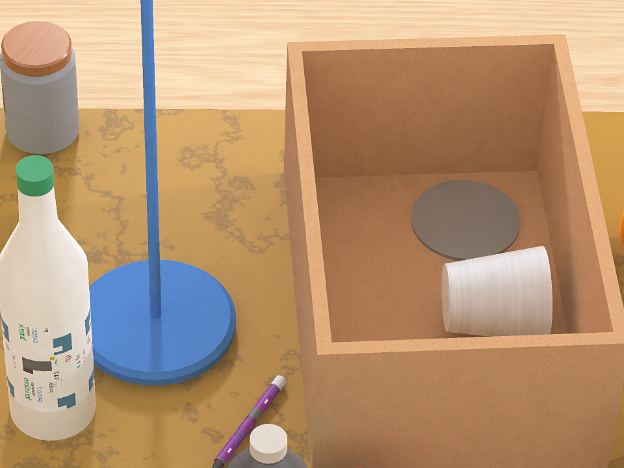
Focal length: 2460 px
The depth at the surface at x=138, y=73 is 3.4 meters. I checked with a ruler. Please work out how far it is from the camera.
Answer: The answer is 3.4 meters.
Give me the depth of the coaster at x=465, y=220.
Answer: 2.37 meters from the camera.
